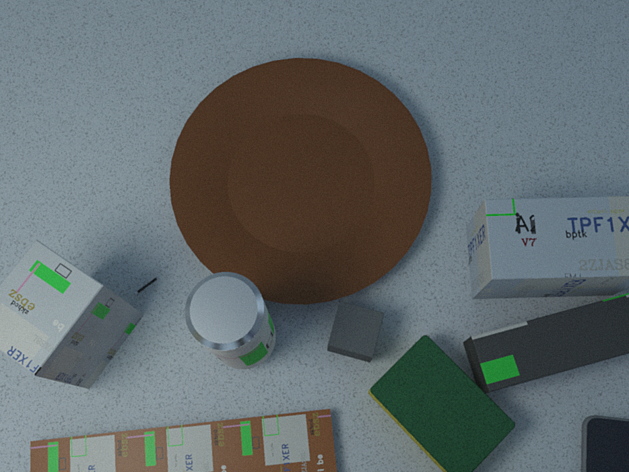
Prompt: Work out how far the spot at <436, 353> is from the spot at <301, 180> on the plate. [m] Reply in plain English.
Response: They're about 0.191 metres apart.

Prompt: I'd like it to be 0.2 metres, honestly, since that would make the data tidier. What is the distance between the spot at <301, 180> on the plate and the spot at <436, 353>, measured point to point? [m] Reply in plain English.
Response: It comes to 0.191 metres.

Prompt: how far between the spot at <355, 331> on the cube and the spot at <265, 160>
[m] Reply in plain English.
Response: The distance is about 0.178 metres.

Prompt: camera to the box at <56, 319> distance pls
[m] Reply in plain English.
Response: Its depth is about 0.505 metres.

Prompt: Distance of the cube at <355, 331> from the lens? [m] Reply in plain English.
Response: I'd estimate 0.585 metres.

